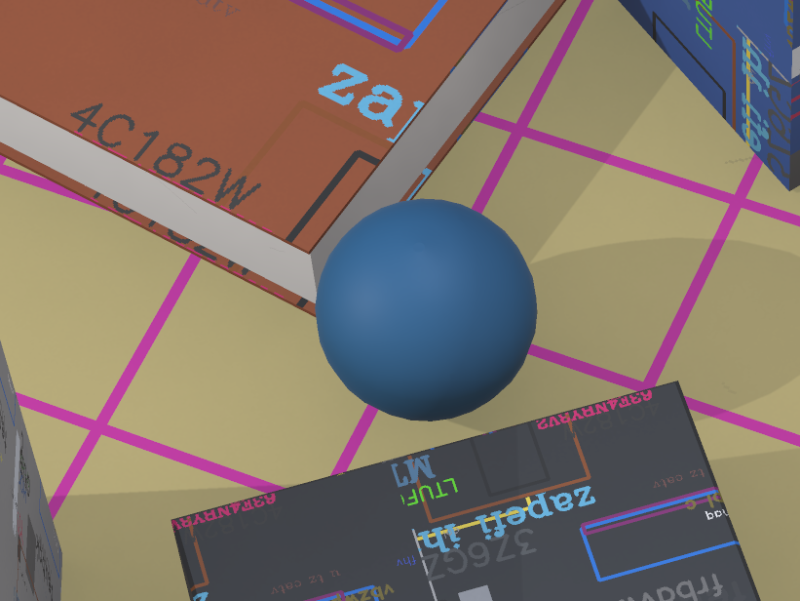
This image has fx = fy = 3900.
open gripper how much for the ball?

about 3.9 cm

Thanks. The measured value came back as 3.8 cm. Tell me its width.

3.8 cm

